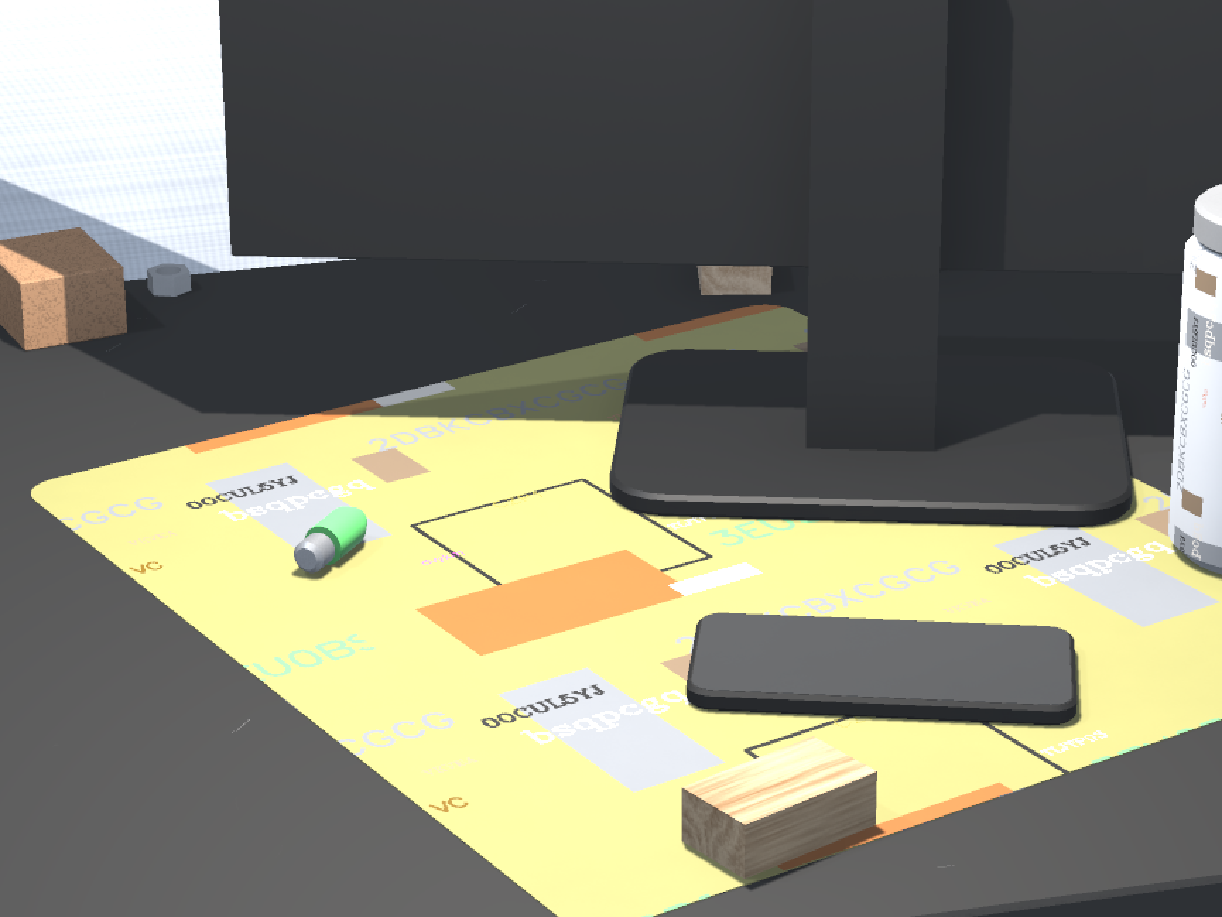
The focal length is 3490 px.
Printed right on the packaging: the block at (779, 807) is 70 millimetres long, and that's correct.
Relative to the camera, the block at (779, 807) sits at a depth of 1193 millimetres.
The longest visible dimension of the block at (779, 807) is 70 millimetres.
